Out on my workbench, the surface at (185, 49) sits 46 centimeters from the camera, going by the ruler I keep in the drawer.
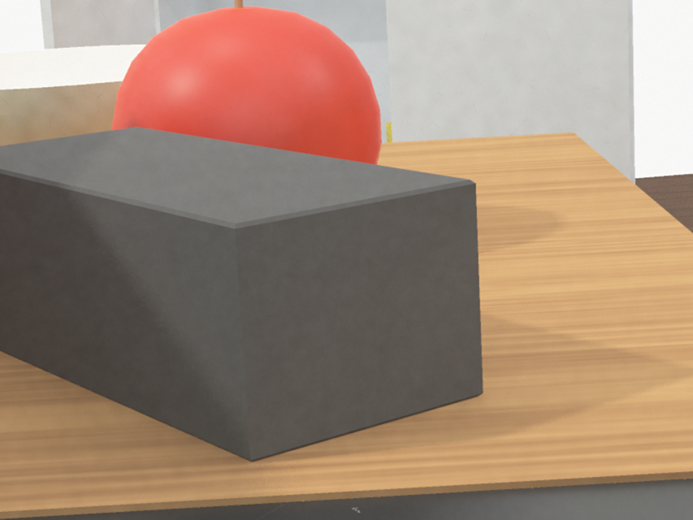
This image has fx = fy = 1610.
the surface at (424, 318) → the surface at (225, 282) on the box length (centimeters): 4.7
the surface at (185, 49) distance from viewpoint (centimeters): 46
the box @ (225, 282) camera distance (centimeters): 30.5
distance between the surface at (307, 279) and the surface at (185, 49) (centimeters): 16.7
